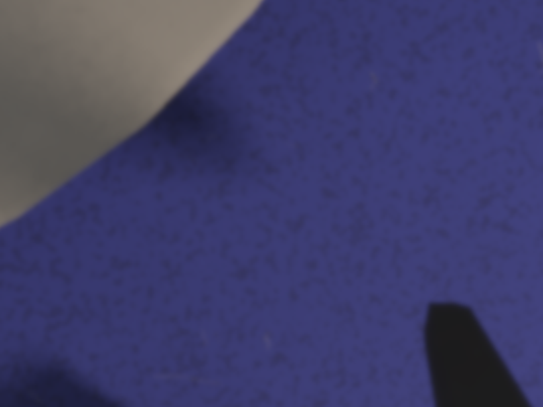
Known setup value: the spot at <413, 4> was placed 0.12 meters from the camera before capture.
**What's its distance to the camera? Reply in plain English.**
Relative to the camera, the spot at <413, 4> sits at a depth of 0.12 meters.

